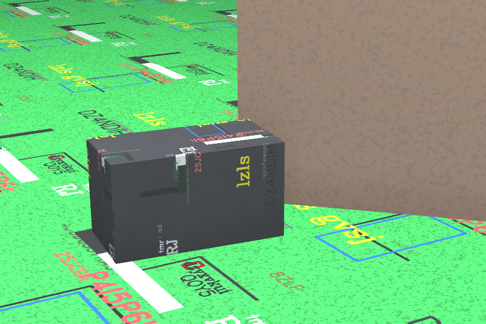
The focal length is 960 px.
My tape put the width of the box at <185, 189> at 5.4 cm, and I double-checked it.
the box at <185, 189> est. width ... 5.4 cm
